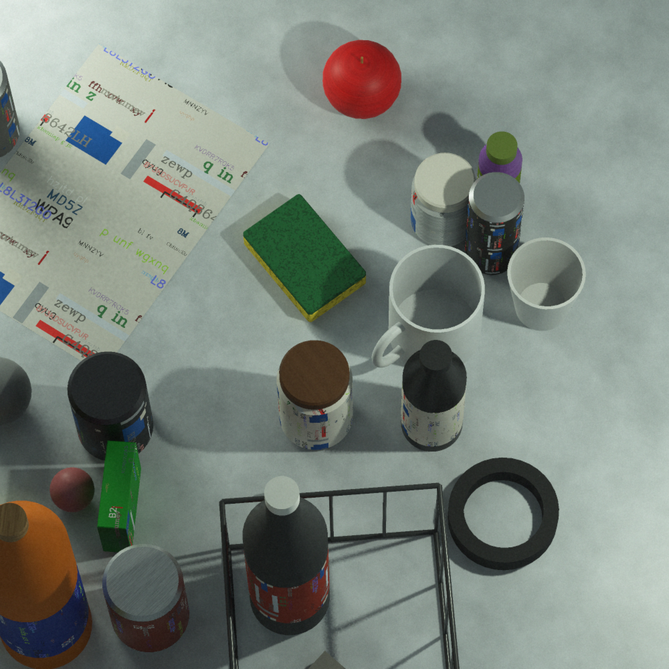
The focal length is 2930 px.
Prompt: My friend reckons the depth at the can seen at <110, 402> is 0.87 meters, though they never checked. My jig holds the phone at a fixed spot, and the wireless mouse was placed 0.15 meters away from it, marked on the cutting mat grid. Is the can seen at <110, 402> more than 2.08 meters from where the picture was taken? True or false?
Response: true

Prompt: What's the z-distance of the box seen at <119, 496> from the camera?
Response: About 2.74 meters.

